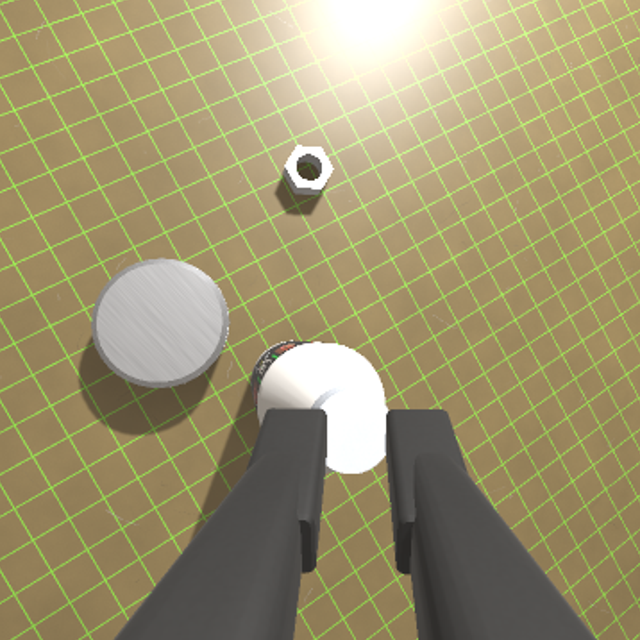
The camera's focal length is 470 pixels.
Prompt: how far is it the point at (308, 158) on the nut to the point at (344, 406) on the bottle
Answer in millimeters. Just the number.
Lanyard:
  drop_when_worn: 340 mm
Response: 247

